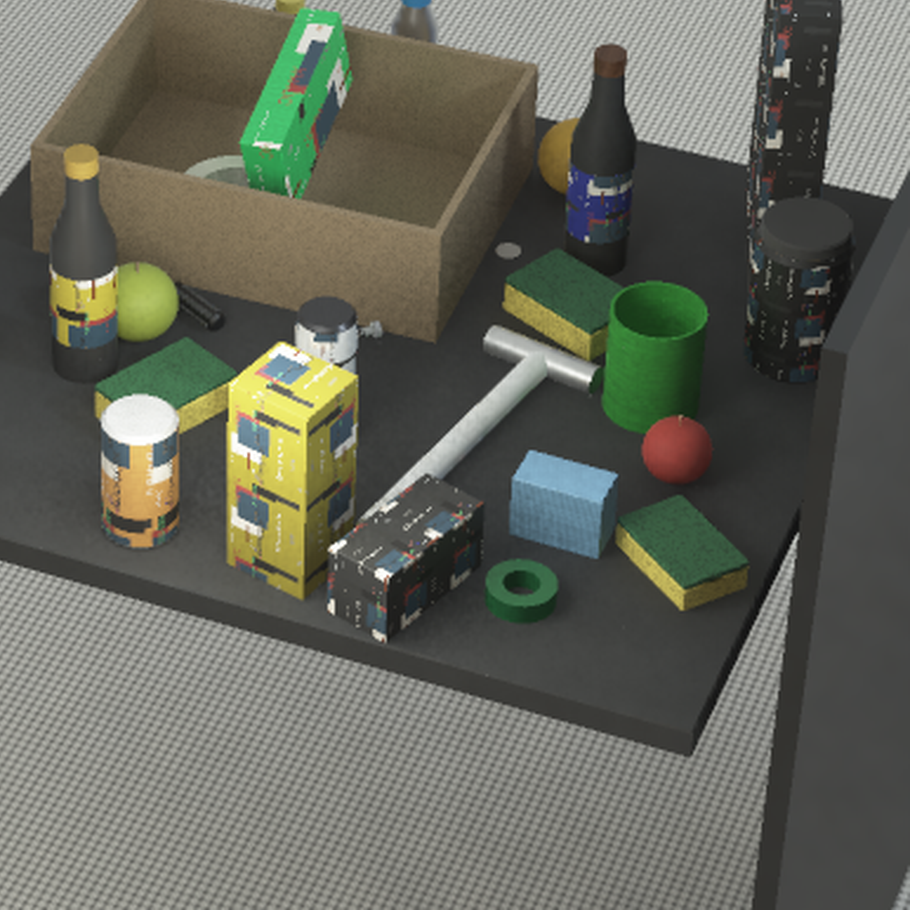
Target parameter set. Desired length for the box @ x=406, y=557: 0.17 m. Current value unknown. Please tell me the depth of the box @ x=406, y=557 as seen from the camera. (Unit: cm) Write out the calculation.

Real size ≈ 15.3 cm
Opposite edges: (334, 613), (476, 499)
Size in the image = √((476 - 334)² + (613 - 499)²) = 182 px
Focal length ≈ 3840 px
Depth = focal length × real size / size in the image = 3840 × 15.3 / 182 = 322.8 cm
